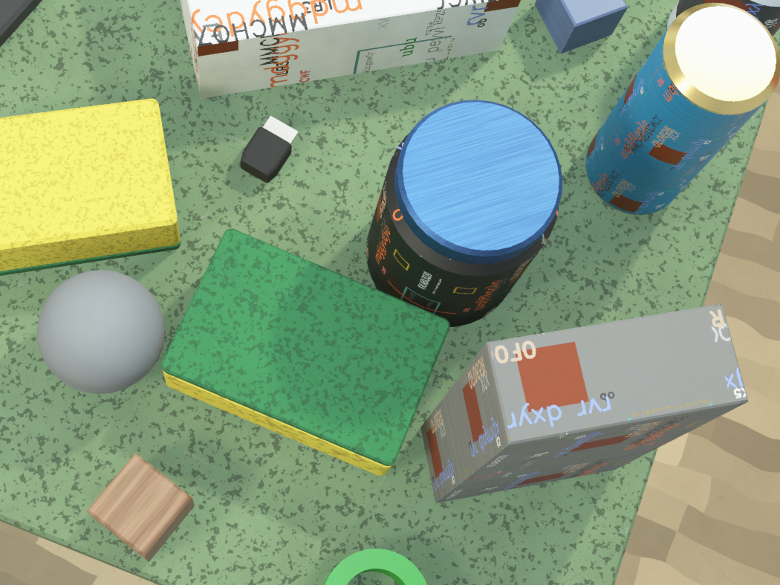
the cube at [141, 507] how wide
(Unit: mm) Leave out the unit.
35
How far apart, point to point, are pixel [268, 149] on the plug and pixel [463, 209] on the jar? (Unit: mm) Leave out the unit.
143
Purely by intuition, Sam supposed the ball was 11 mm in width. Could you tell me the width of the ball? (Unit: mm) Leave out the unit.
55
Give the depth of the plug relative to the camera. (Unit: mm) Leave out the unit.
620
